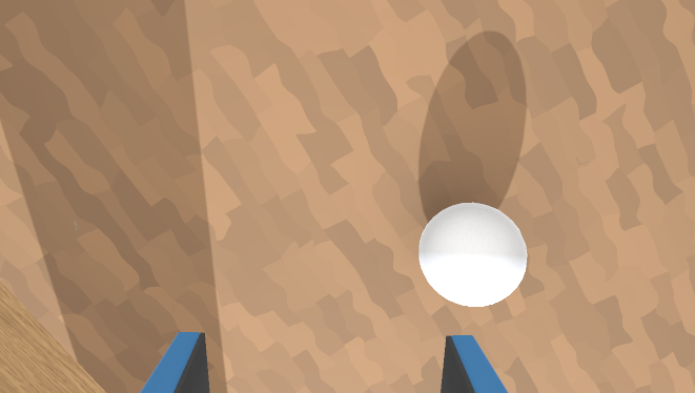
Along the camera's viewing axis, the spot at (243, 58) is 17.7 centimetres out.
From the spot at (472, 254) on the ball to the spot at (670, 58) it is 12 centimetres.
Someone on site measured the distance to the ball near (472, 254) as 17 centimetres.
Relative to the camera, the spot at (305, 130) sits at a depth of 19 centimetres.
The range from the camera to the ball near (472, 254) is 17 centimetres.
